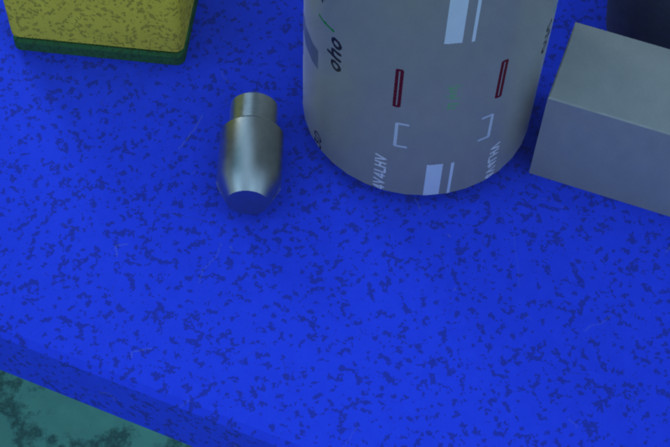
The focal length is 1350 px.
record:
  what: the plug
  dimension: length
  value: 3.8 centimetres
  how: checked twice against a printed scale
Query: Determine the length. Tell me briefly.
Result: 3.8 centimetres, as you mentioned.
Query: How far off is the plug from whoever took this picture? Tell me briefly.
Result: 39.4 centimetres from the camera.
